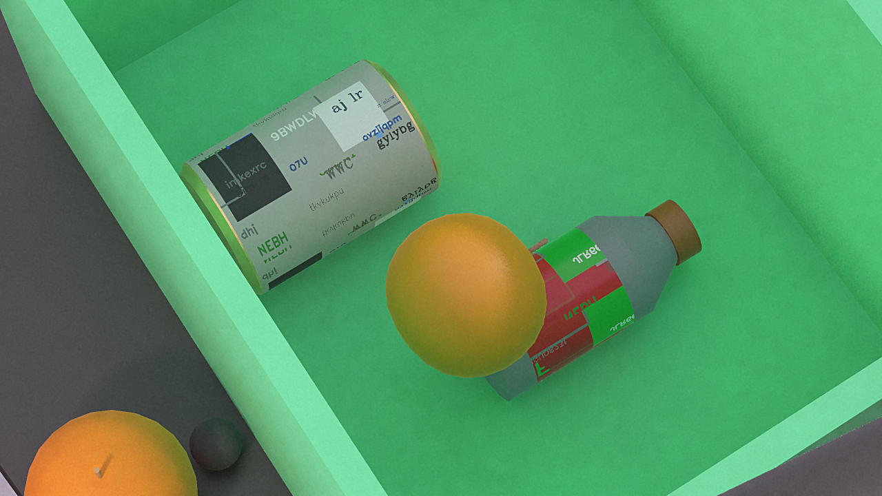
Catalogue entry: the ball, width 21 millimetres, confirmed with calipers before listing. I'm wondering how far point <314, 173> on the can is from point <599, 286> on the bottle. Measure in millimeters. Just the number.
122
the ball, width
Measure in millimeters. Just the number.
21
